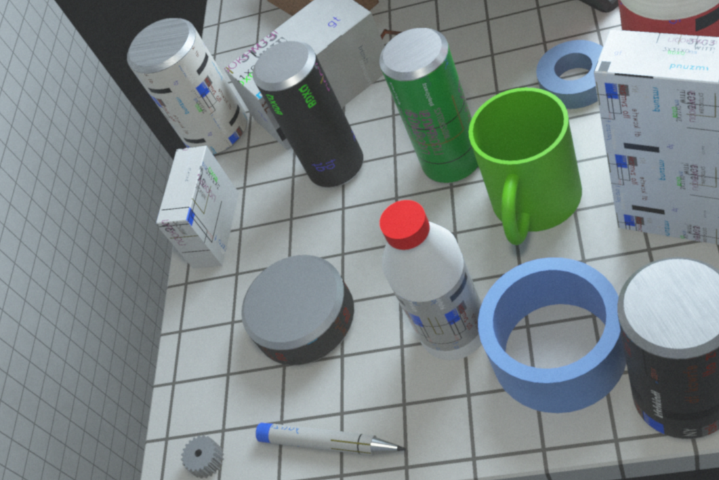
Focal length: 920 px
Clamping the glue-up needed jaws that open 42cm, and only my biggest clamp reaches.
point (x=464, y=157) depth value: 74.8cm.
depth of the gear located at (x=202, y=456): 68.2cm.
